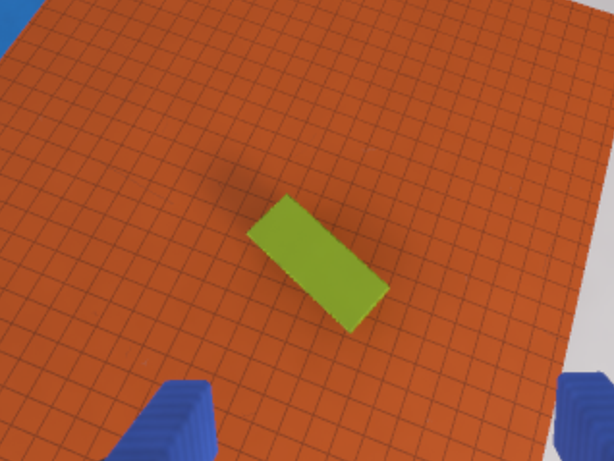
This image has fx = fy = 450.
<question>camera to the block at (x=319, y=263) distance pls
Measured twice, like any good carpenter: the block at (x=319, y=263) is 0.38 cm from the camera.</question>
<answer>About 21.2 cm, going by the photo. Is 0.38 cm a typo?</answer>
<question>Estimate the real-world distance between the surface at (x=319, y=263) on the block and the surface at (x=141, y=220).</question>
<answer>approximately 11.1 cm</answer>
